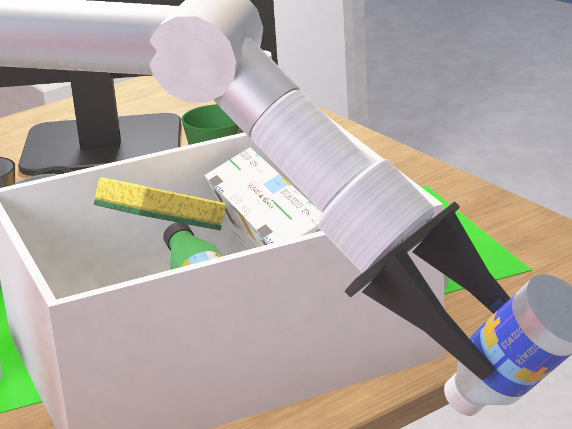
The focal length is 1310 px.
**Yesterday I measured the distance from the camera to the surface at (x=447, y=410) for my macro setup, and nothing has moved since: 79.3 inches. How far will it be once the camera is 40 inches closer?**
39.3 inches

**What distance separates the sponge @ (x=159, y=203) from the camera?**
~35.9 inches

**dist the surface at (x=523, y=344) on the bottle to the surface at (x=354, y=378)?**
~12.8 inches

